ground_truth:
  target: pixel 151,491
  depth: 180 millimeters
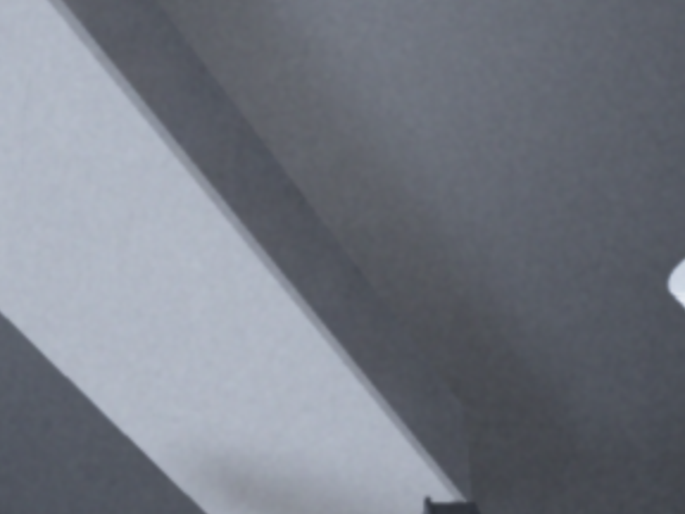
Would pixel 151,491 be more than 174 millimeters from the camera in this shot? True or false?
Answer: True
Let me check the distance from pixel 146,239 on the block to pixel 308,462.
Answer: I get 52 millimeters.
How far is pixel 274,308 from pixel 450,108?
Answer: It comes to 47 millimeters.
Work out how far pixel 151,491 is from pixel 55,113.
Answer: It comes to 117 millimeters.
